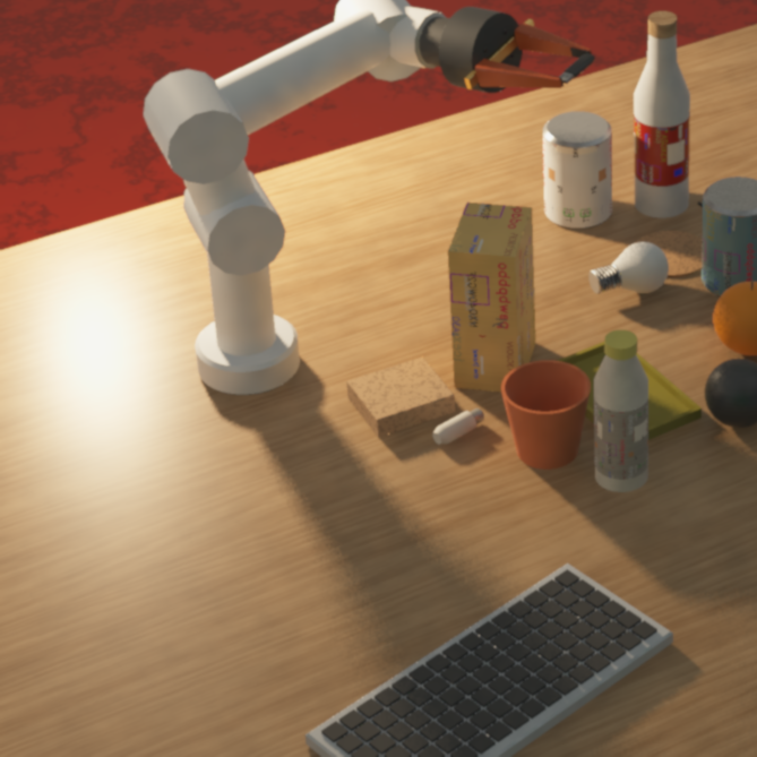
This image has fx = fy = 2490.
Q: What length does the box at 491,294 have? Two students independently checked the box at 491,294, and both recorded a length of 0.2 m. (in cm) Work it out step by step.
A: Real size ≈ 20.0 cm (your figure)
Answer: 20.0 cm
